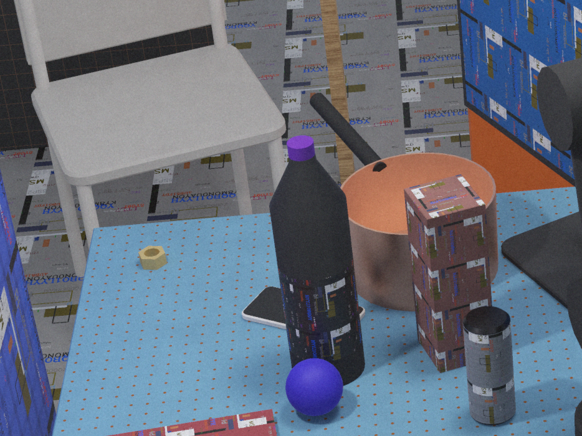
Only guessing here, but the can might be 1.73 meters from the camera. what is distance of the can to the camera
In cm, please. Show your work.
Real size ≈ 5.3 cm
Edges: (466, 367), (513, 364)
Size in the image = √((513 - 466)² + (367 - 364)²) = 47 px
Focal length ≈ 1880 px
Depth = focal length × real size / size in the image = 1880 × 5.3 / 47 = 212.0 cm
